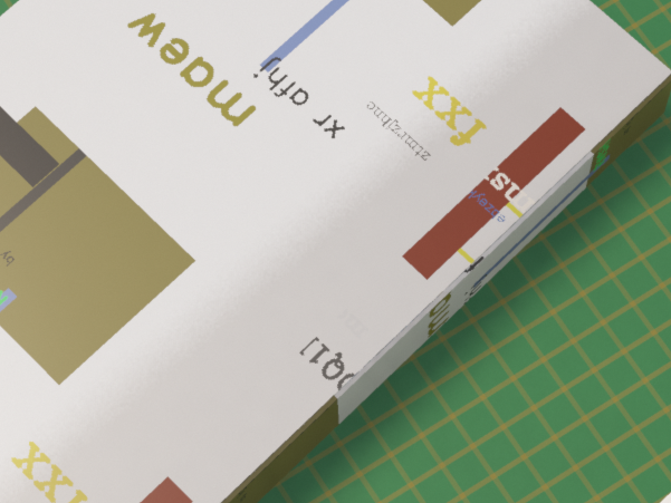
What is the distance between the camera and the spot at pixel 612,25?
49.8 centimetres

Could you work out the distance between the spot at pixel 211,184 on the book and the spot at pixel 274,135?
1.9 centimetres

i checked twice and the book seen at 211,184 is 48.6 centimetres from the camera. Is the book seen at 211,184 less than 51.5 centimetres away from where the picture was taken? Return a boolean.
True

